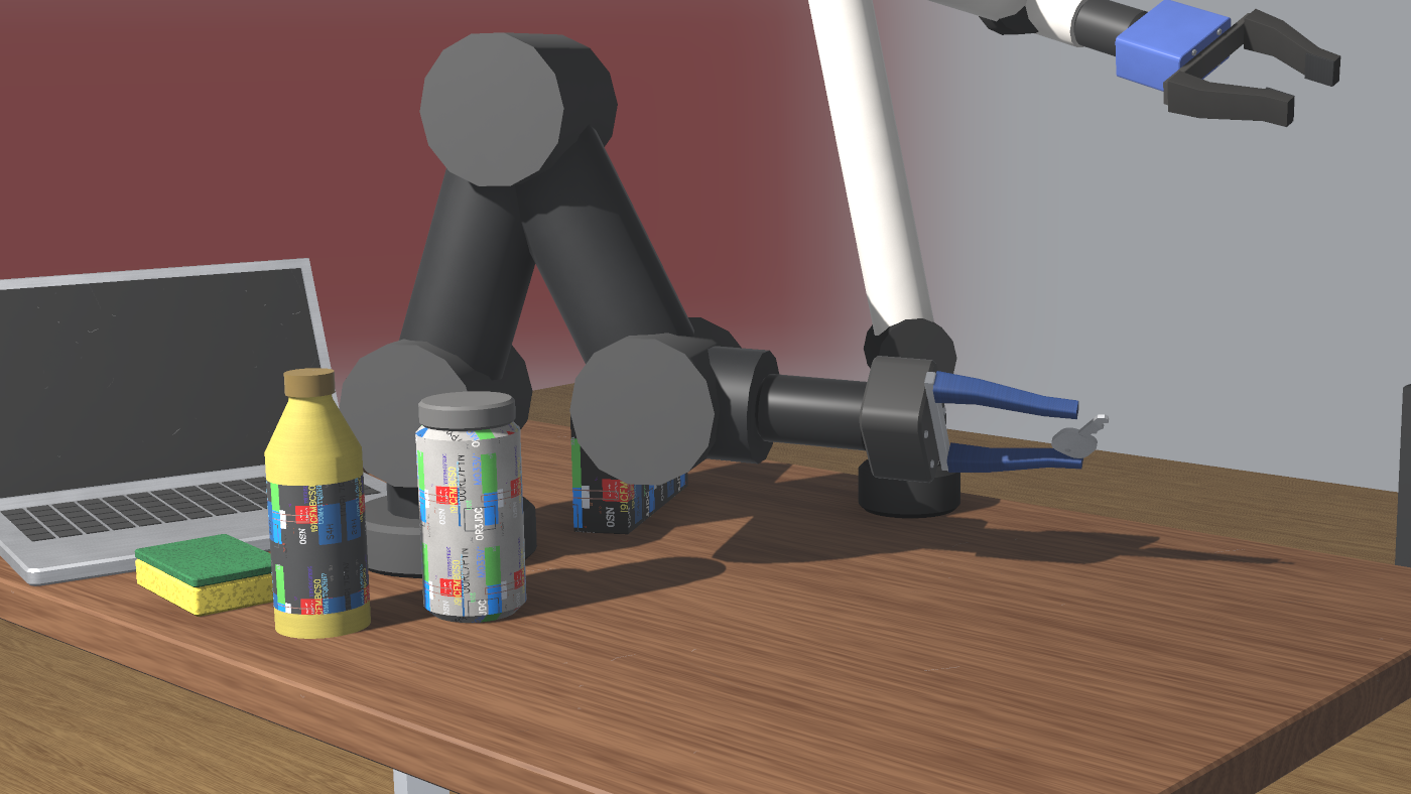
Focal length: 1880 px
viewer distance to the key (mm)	1186
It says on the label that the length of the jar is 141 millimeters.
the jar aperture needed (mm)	63
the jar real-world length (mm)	141
